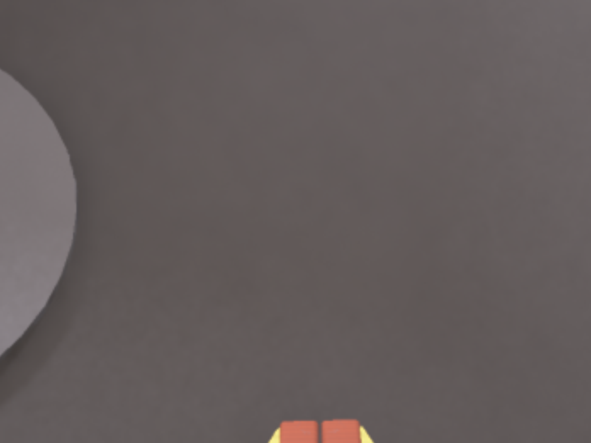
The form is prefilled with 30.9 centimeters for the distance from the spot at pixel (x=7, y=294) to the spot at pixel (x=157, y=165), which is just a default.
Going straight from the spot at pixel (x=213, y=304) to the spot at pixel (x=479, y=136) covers 9.4 centimeters.
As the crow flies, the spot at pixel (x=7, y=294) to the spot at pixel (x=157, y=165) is 4.8 centimeters.
